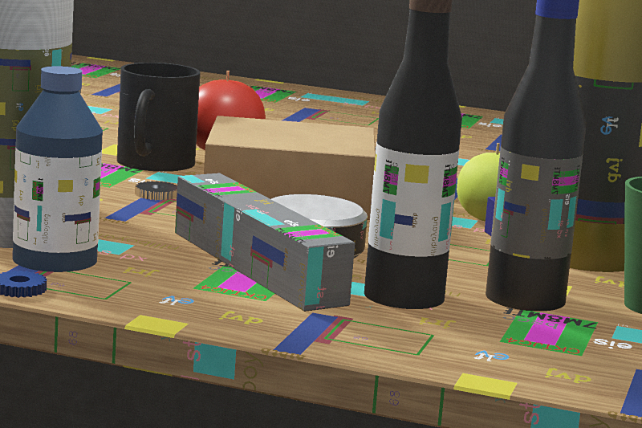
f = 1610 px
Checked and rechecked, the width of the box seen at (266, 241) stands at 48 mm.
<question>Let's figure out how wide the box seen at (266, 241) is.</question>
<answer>48 mm wide.</answer>
